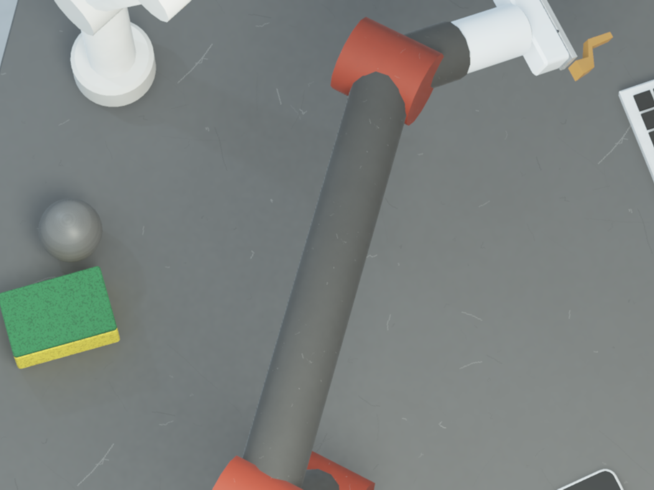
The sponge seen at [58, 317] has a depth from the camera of 315 centimeters.
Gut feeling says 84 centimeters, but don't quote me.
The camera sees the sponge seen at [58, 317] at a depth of 315 centimeters.
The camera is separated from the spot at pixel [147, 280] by 320 centimeters.
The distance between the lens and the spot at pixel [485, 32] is 307 centimeters.
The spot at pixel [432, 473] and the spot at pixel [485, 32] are 39 centimeters apart.
